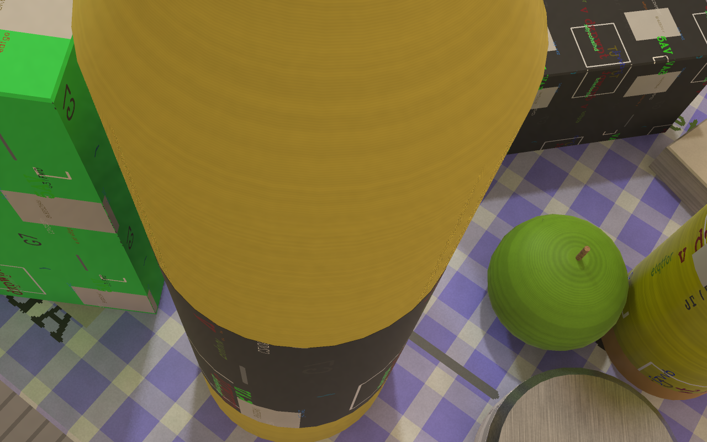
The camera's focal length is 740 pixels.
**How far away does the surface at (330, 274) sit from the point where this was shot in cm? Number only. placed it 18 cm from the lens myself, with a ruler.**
18

